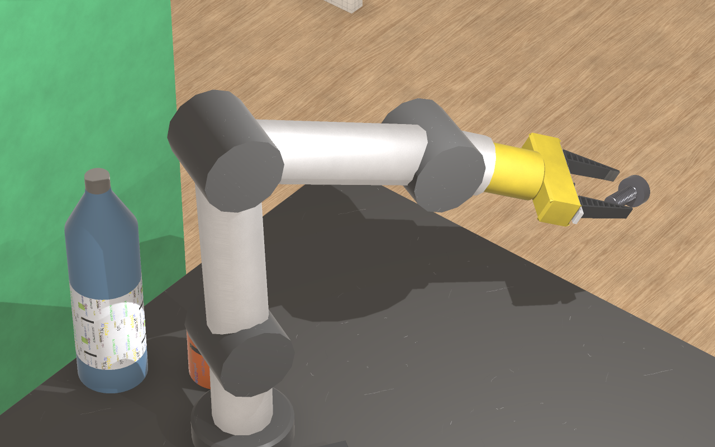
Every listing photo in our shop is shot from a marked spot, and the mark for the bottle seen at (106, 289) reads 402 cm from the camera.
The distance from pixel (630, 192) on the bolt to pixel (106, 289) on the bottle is 83 cm.
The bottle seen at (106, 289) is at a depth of 402 cm.
